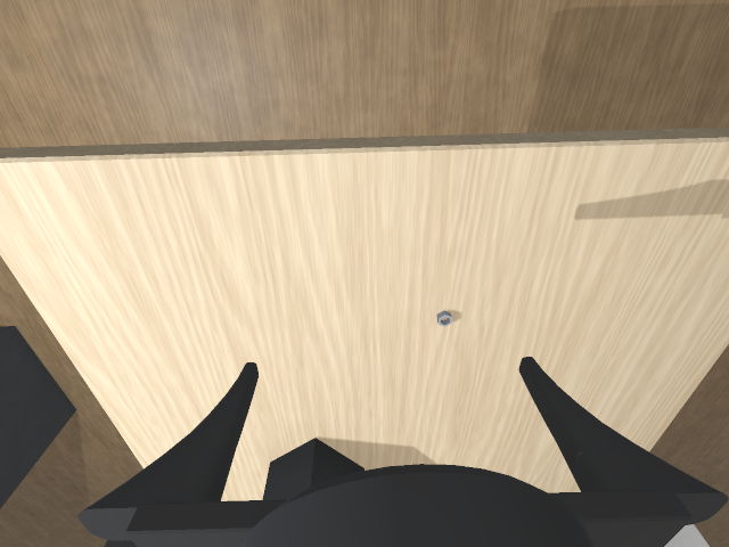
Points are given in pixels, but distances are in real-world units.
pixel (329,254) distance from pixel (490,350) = 5.8 in
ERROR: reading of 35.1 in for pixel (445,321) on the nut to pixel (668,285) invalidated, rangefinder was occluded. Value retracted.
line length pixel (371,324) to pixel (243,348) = 3.9 in
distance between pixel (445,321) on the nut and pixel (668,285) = 6 in
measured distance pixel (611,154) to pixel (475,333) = 5.5 in
